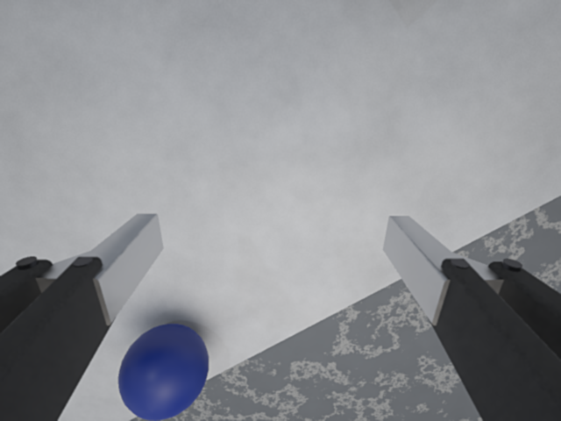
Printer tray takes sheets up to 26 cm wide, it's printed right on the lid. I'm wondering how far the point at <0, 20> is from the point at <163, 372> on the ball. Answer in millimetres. 238 millimeters
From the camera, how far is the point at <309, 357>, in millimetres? 1223 millimeters
